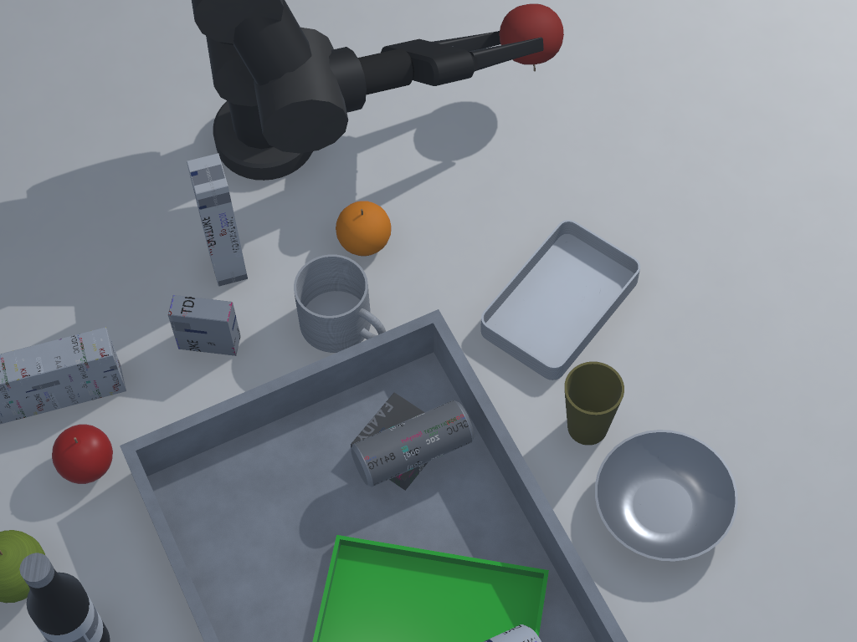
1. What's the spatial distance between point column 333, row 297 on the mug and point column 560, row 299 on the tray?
0.9 ft
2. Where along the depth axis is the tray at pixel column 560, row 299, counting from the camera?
6.4 ft
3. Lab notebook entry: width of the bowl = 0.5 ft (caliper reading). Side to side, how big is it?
0.5 ft
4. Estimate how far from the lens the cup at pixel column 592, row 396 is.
5.8 ft
